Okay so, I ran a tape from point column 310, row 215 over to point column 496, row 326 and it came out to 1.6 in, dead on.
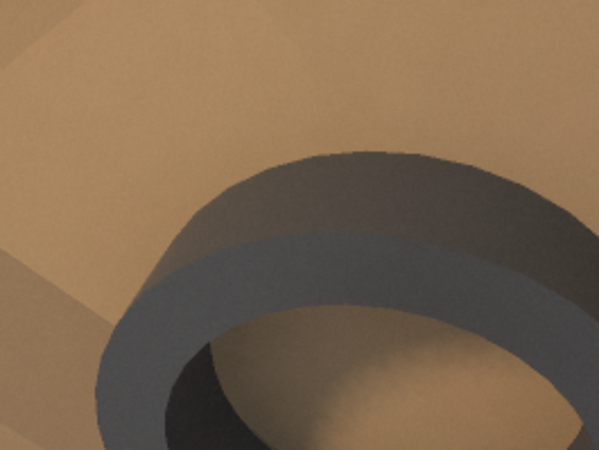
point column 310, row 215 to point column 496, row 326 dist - 1.6 in
